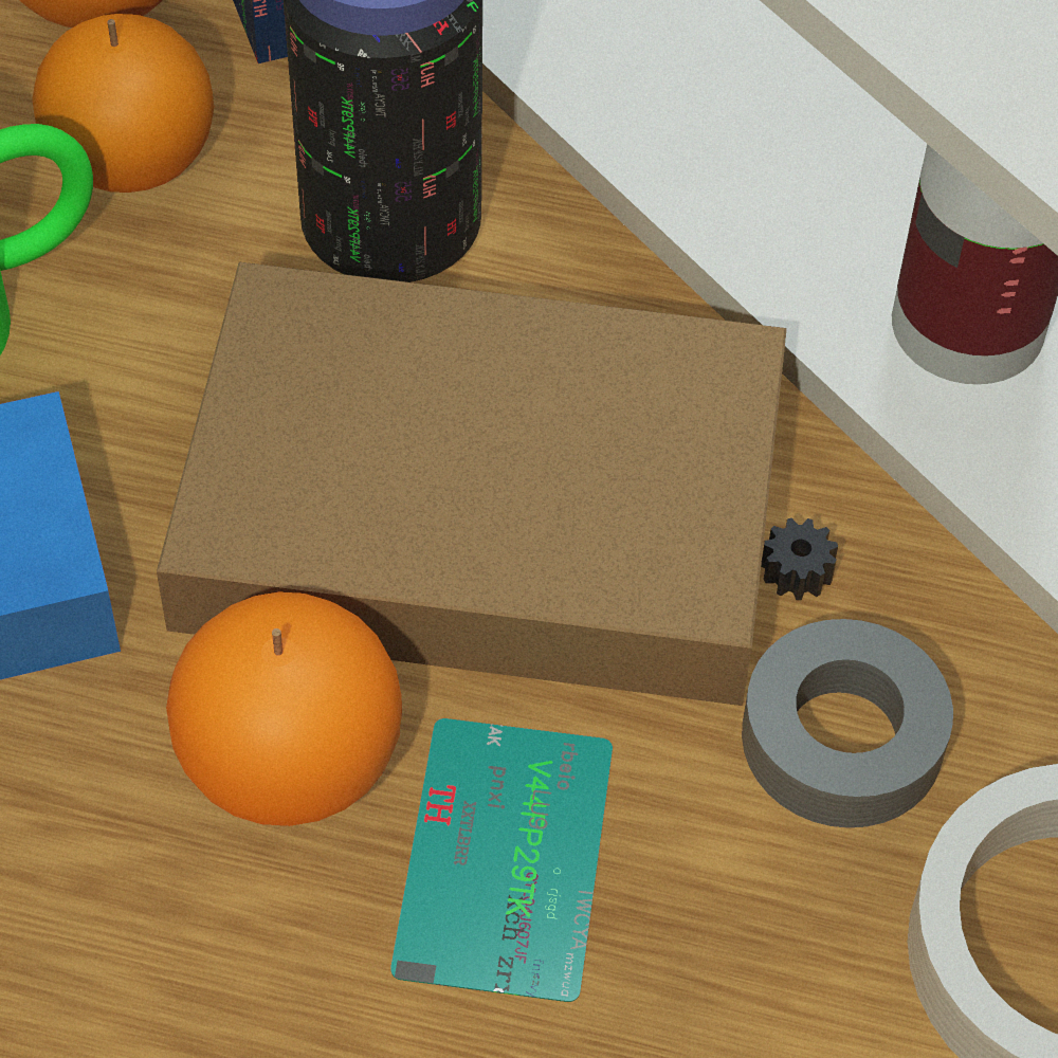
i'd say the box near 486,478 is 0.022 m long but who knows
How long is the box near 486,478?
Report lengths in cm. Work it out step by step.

Distance ≈ 80.2 cm
Edges: (190, 445), (765, 517)
Size in the image = √((765 - 190)² + (517 - 445)²) = 579 px
Focal length ≈ 2640 px
Physical size = distance · size in the image / focal length = 80.2 · 579 / 2640 = 17.6 cm
